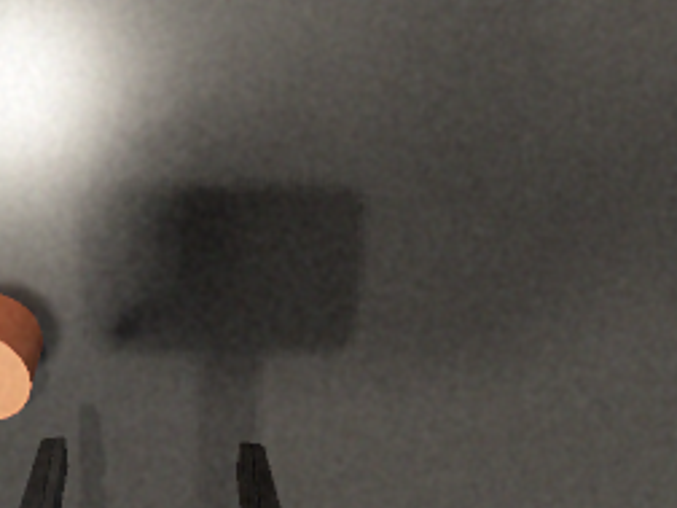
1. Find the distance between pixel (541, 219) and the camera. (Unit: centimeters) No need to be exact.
18cm
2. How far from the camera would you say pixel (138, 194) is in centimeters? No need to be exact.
15cm
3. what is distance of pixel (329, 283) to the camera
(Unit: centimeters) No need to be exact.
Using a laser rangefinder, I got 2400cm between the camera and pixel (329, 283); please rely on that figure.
It looks closer to 18cm, so I'd double-check that 2400cm.
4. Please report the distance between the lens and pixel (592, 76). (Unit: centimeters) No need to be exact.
17cm
